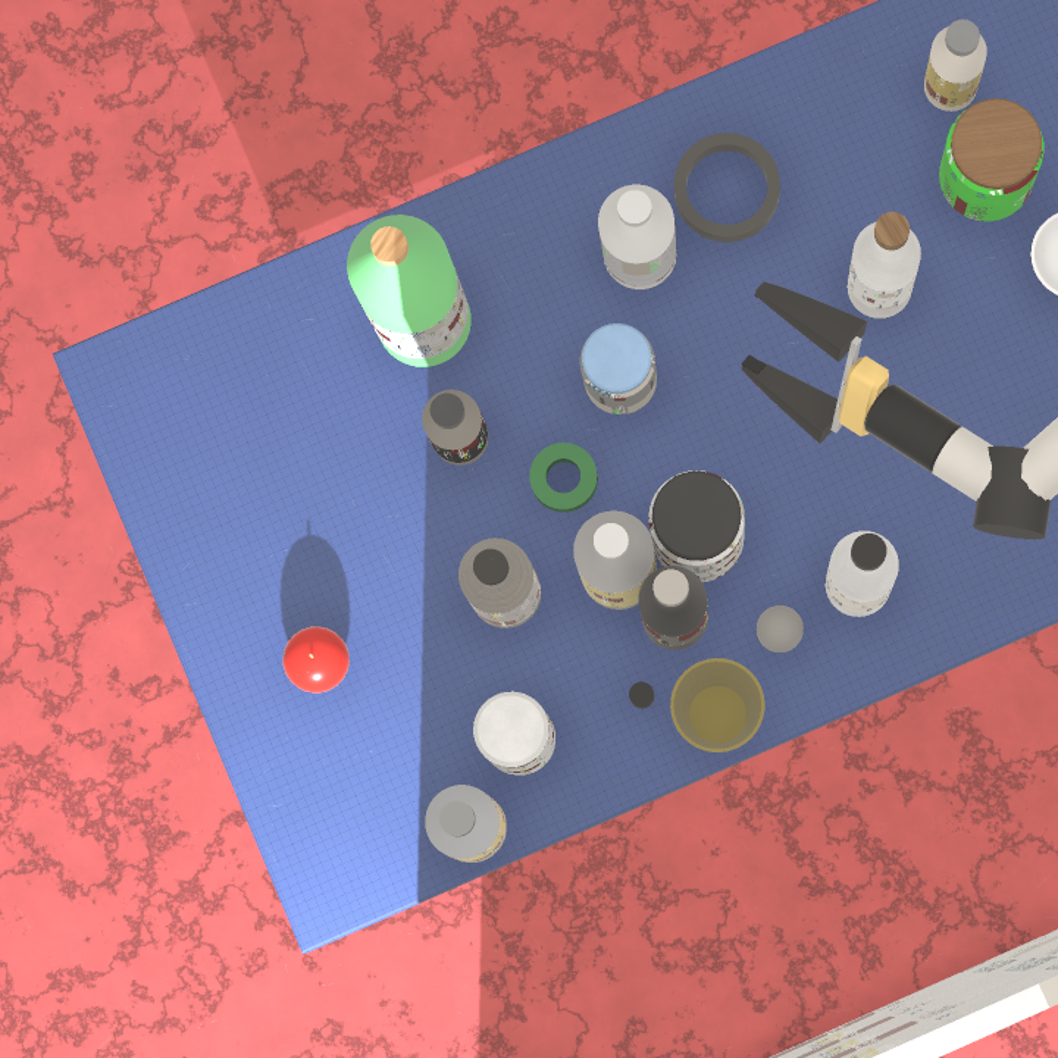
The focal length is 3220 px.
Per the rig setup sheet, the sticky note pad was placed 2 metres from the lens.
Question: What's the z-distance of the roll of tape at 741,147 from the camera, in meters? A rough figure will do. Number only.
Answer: 3

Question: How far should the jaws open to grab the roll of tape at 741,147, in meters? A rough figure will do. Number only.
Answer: 0.1

